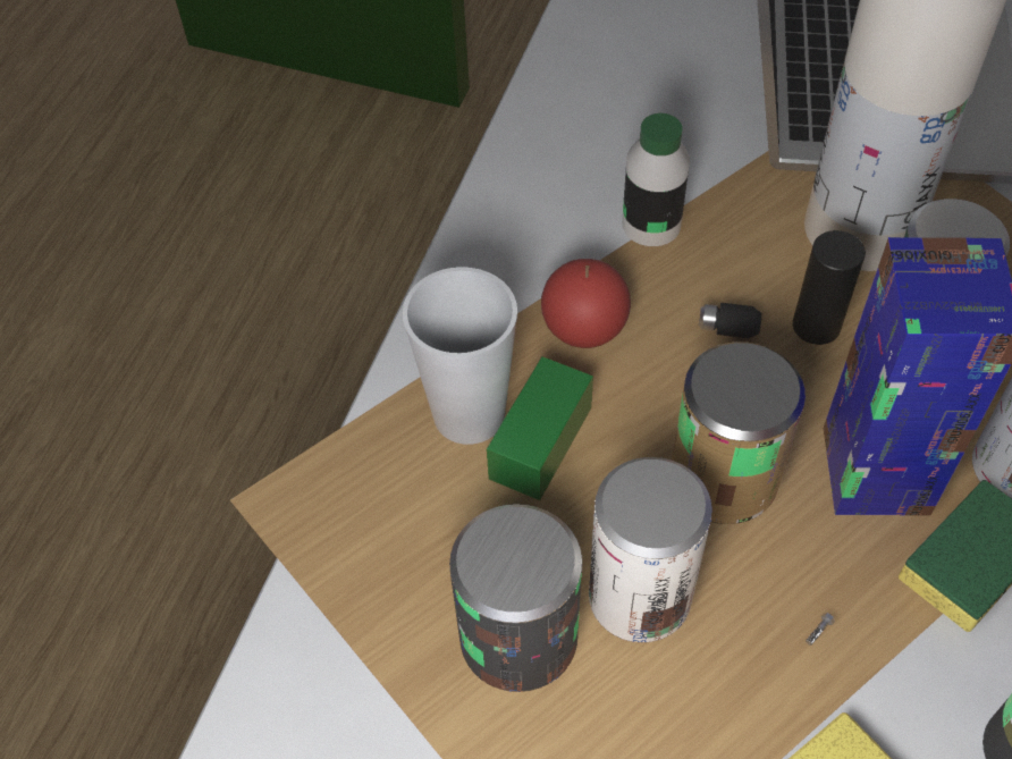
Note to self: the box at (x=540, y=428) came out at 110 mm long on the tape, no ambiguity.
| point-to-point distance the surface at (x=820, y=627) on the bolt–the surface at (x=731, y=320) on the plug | 285 mm |
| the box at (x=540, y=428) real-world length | 110 mm |
